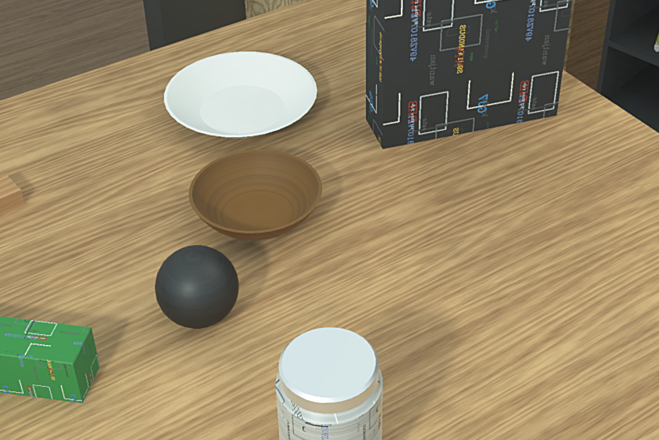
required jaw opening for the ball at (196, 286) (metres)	0.06
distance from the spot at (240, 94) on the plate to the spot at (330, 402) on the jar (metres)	0.52
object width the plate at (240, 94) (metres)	0.15
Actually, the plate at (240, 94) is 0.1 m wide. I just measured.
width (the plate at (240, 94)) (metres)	0.1
